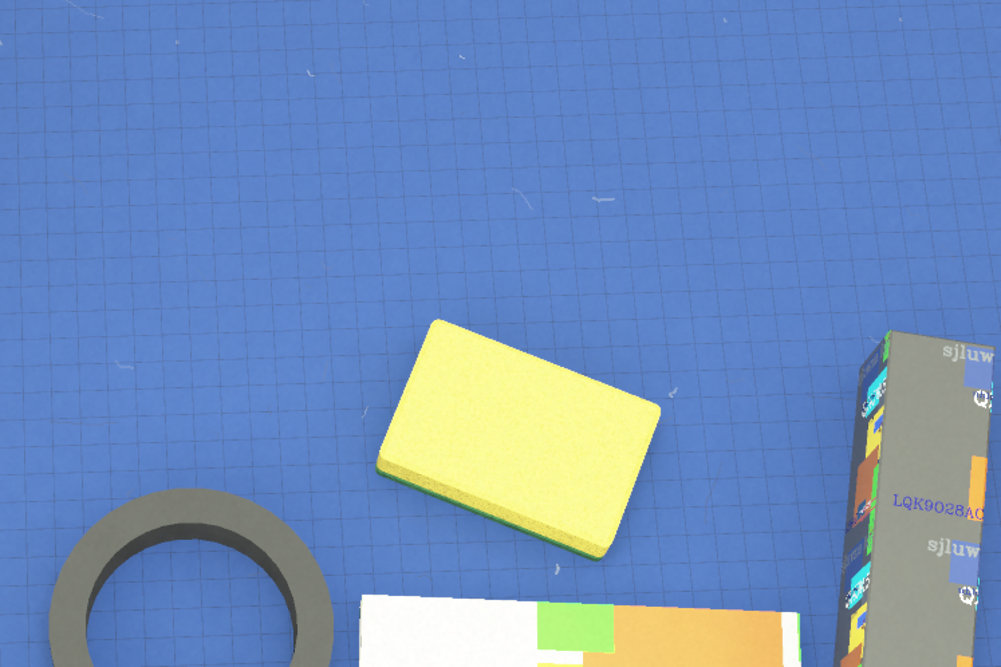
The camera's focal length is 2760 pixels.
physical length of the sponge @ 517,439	8.9 cm
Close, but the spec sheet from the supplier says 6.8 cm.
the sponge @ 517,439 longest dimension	6.8 cm
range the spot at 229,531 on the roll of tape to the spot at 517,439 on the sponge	8.5 cm
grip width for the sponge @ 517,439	4.7 cm
